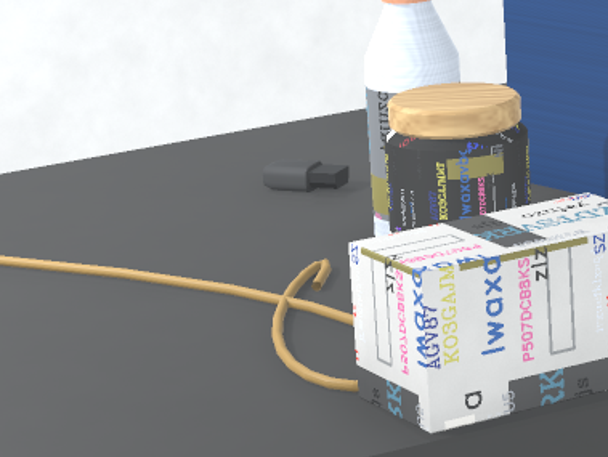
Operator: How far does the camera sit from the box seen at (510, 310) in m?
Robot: ~1.38 m
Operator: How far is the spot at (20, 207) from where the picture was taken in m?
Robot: ~1.83 m
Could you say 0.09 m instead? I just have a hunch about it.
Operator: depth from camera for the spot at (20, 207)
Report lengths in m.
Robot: ~1.83 m
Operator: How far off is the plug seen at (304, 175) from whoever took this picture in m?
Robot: ~1.81 m
